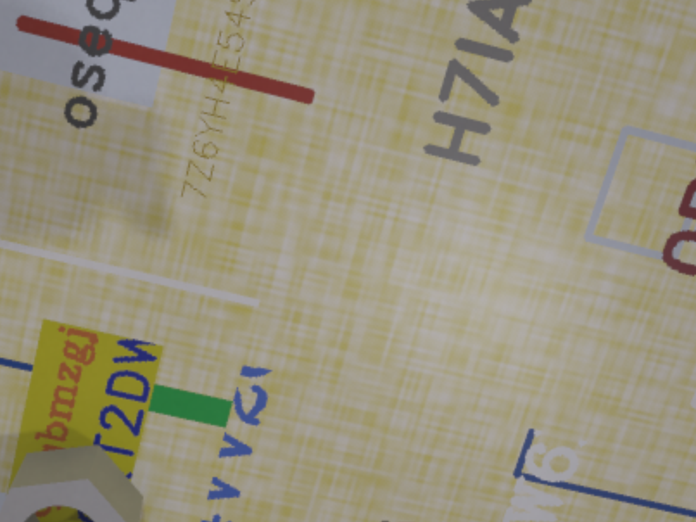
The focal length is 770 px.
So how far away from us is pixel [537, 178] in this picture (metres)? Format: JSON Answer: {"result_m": 0.233}
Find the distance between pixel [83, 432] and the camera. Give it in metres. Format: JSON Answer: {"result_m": 0.23}
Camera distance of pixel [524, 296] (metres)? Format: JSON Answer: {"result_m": 0.242}
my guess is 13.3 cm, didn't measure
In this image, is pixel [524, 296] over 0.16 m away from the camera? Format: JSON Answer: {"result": true}
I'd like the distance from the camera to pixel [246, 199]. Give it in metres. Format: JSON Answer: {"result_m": 0.22}
